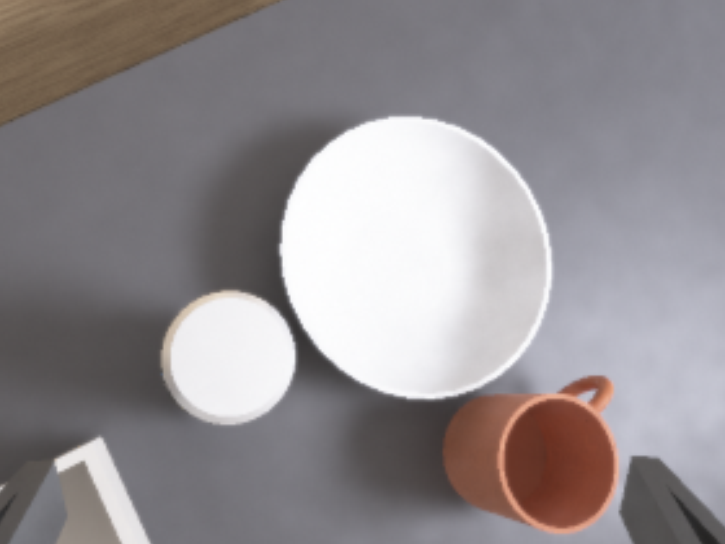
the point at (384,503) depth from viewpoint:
48.1 centimetres
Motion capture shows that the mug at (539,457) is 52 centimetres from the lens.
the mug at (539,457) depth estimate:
52 centimetres
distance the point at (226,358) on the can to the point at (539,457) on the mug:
27.3 centimetres
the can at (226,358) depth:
35.3 centimetres
